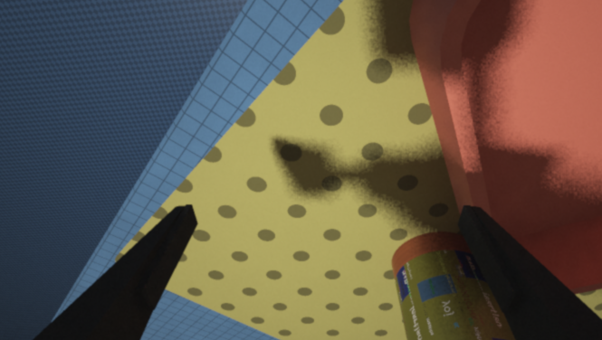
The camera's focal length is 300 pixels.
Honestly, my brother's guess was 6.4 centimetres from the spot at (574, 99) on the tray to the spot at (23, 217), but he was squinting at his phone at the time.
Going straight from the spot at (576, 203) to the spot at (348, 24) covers 17.1 centimetres.
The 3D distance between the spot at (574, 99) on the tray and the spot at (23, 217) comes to 160.3 centimetres.
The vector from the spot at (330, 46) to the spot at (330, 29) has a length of 0.7 centimetres.
